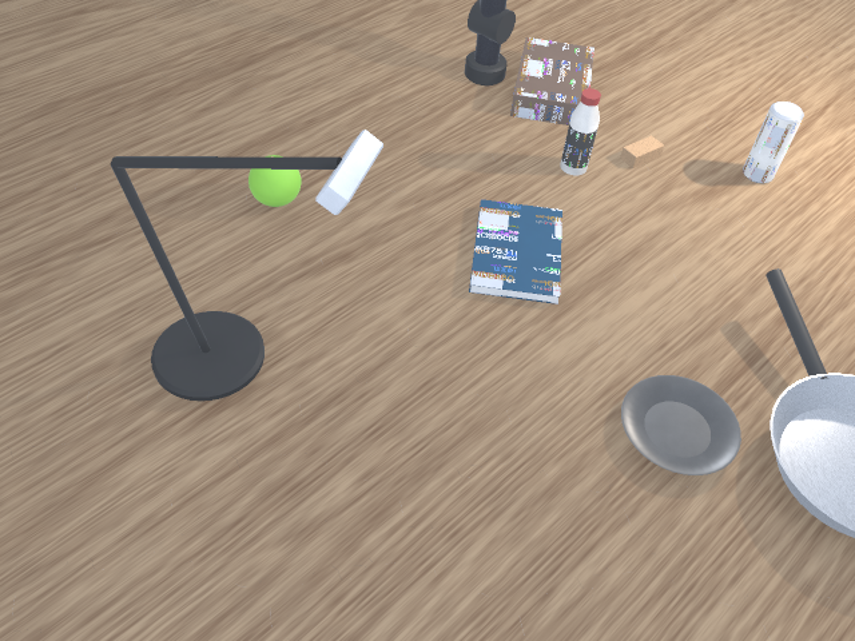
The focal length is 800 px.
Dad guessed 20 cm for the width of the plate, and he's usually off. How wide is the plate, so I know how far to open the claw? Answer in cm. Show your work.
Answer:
Depth ~ 102.2 cm
Opposite edges: (624, 397), (736, 453)
Span in the image = sqrt((736 - 624)**2 + (453 - 397)**2) = 125 px
Actual span = depth * span in the image / focal length = 102.2 * 125 / 800 = 16.0 cm
